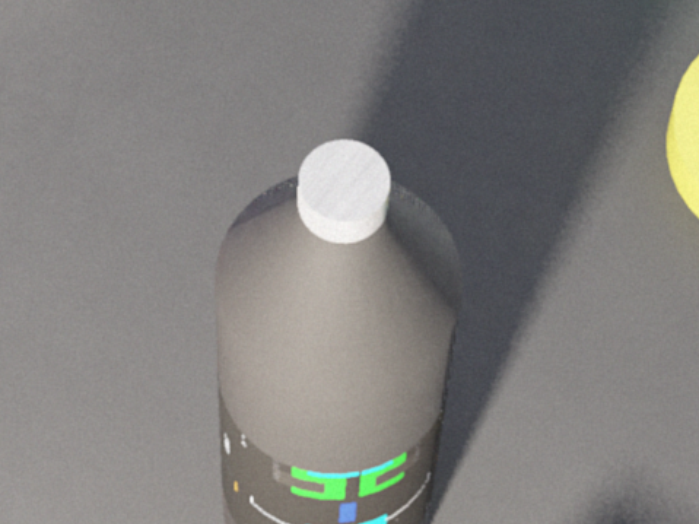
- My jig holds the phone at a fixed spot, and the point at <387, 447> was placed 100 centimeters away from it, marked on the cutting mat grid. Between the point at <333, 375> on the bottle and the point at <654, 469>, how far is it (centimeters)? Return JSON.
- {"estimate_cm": 27.4}
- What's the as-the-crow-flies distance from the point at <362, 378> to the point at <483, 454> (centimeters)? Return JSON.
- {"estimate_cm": 24.3}
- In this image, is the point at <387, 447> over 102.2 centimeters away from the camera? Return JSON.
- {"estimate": false}
